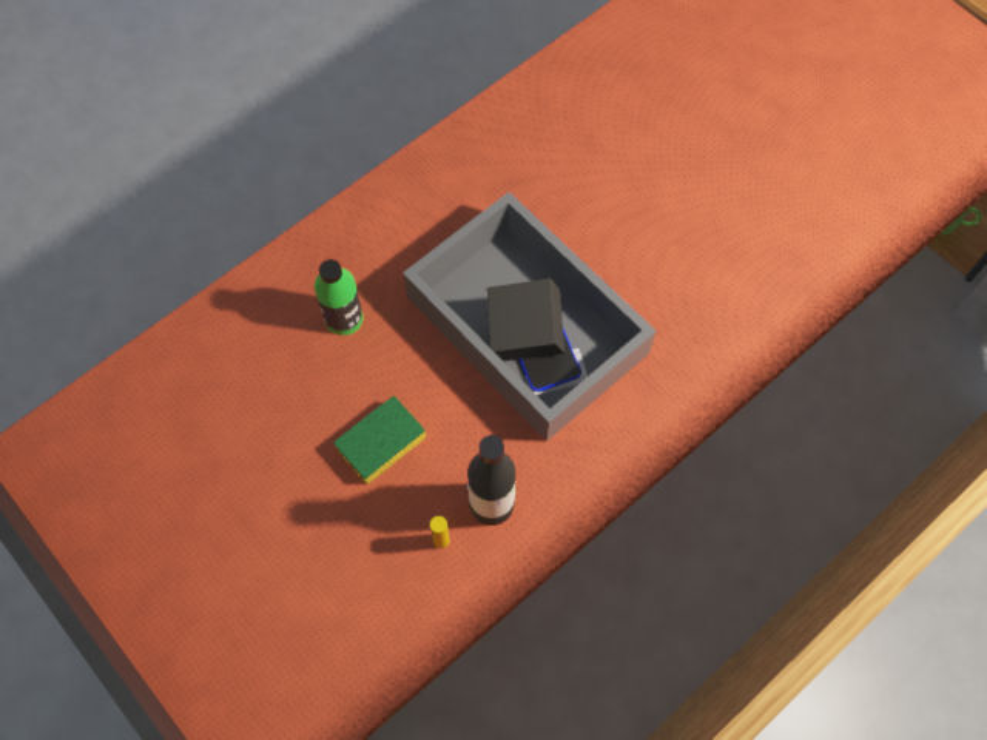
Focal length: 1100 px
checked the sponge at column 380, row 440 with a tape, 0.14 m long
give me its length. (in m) According to the information above, 0.14 m.
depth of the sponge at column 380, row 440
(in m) The depth is 1.92 m.
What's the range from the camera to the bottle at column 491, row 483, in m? Depth: 1.71 m.
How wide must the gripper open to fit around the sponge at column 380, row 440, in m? 0.09 m
